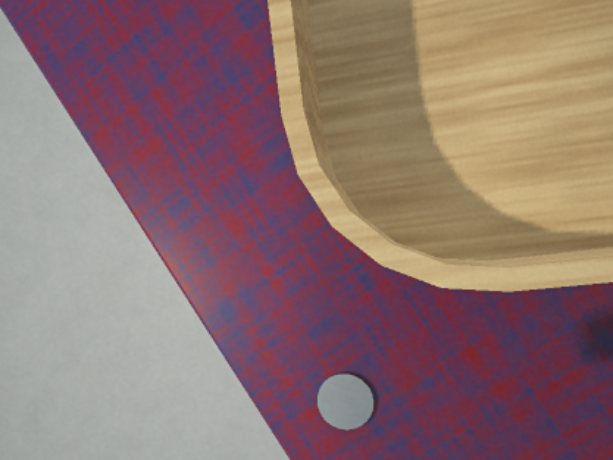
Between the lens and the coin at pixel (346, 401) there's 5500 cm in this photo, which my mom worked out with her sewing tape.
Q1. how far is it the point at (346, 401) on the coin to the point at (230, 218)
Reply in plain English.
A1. It's about 8.4 cm.

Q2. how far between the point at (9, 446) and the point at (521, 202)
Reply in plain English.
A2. About 142.7 cm.

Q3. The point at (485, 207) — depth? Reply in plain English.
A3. Maybe 18.4 cm.

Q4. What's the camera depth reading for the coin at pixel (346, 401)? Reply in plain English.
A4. That 5500 cm doesn't fit this picture. I'd estimate 19.4 cm.

